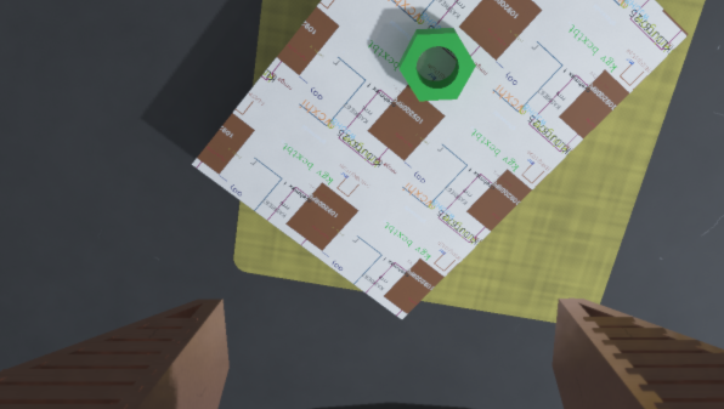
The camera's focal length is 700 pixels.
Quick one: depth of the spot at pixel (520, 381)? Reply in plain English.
Maybe 46.6 cm.
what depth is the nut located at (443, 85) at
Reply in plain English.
34.3 cm from the camera.
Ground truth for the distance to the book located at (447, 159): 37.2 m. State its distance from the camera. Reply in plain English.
I think there's been a mix-up: it looks like 37.2 cm, not 37.2 m.
